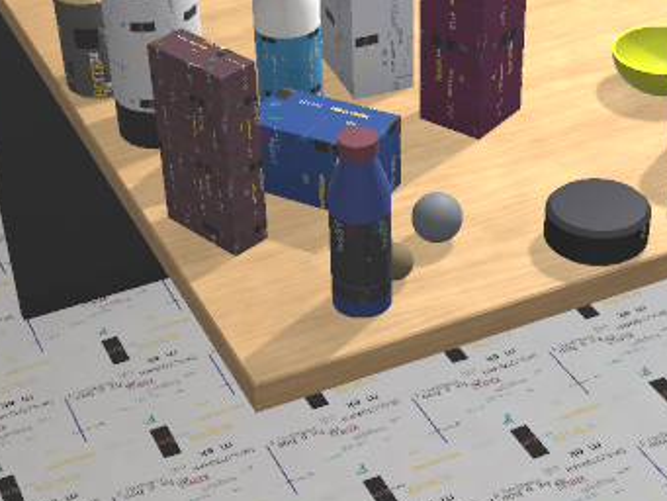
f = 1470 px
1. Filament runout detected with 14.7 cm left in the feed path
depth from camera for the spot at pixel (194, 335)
218 cm
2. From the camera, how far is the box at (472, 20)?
130.9 cm
